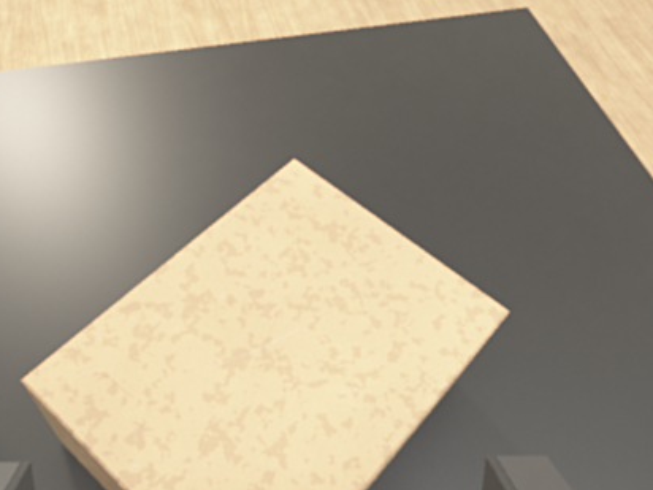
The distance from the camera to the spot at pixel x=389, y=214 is 30.4 cm.
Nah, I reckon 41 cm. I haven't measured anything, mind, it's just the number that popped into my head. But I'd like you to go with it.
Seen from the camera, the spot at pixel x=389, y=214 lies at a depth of 30.4 cm.
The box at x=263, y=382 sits 18.7 cm from the camera.
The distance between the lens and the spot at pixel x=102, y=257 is 26.9 cm.
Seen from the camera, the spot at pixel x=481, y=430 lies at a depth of 25 cm.
